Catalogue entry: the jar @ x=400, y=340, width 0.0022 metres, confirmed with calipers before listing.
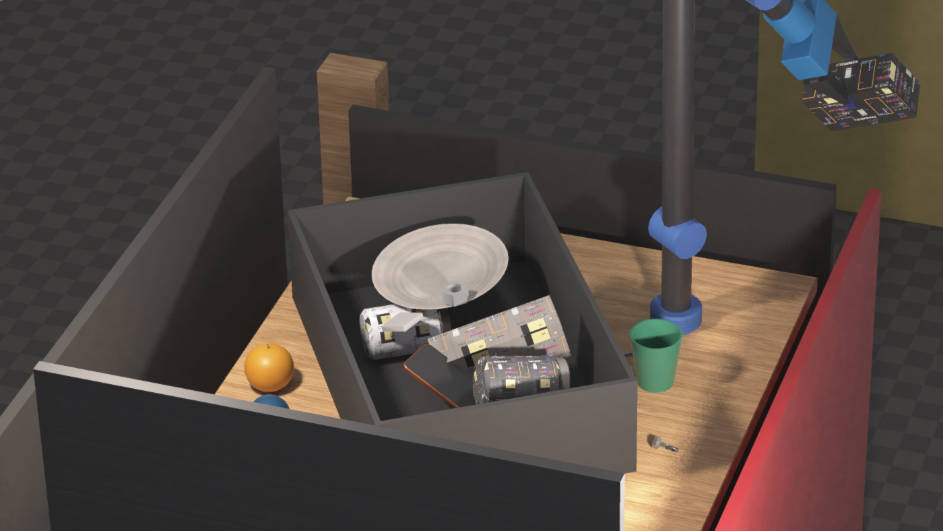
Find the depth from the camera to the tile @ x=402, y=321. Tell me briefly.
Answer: Close to 5.4 metres.
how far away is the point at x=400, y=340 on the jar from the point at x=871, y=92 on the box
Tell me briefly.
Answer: About 0.84 metres apart.
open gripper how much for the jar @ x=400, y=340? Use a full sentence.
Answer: I think there's been a mix-up: it looks like 0.08 metres, not 0.0022 metres.
